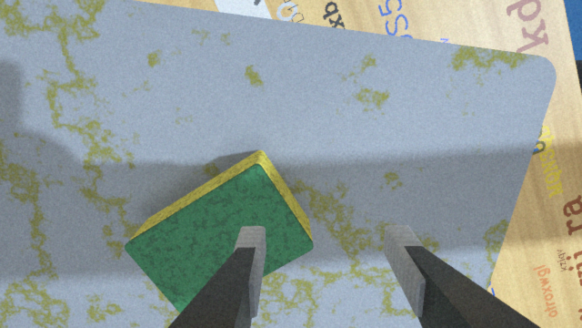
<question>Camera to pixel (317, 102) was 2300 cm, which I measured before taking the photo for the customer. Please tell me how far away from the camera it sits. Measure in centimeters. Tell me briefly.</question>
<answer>It looks closer to 21.6 cm, so I'd double-check that 2300 cm.</answer>
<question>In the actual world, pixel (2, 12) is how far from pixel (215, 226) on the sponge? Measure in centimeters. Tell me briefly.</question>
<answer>Around 17.4 cm.</answer>
